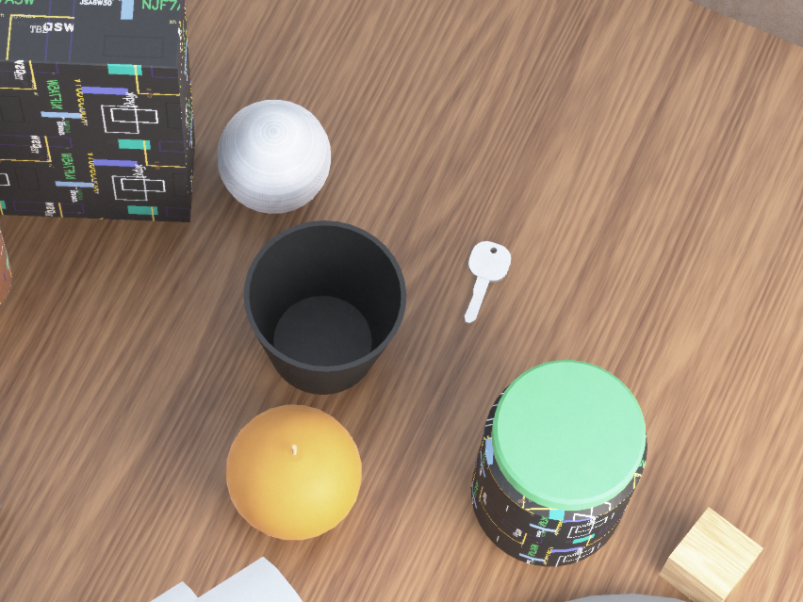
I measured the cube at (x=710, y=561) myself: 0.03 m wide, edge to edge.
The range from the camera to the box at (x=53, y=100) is 1.03 m.
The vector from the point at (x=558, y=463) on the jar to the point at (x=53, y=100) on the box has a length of 0.27 m.
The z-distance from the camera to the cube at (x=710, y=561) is 1.06 m.
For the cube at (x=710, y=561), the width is 0.03 m.
